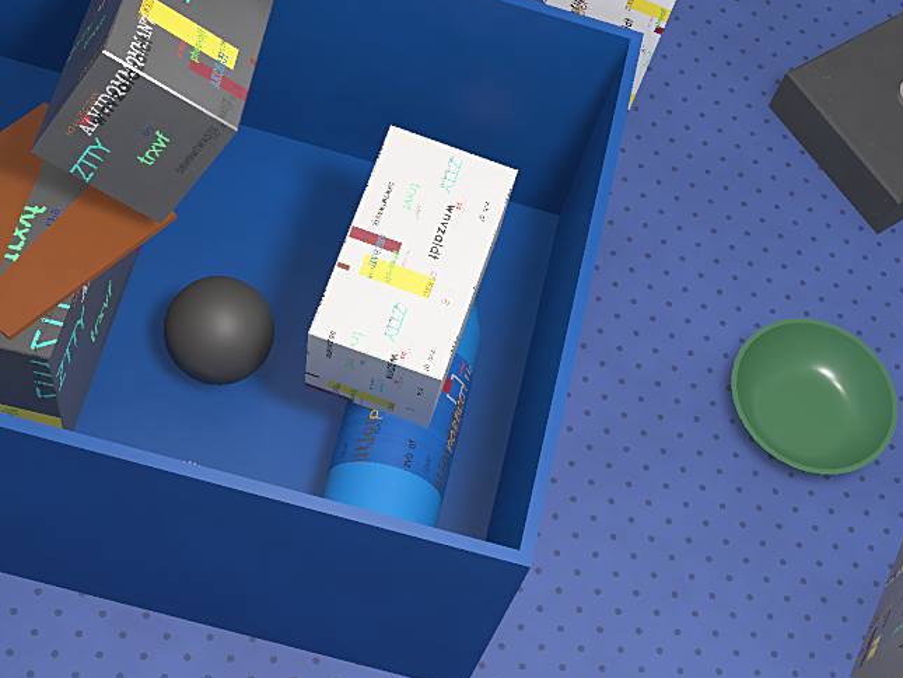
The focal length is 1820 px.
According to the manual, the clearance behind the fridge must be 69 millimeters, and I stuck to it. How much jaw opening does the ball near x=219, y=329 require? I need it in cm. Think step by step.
Depth ≈ 93.4 cm
Edges: (164, 330), (273, 330)
Apparent size = 273 - 164 = 109 px
Physical size = depth · apparent size / focal length = 93.4 · 109 / 1820 = 5.6 cm
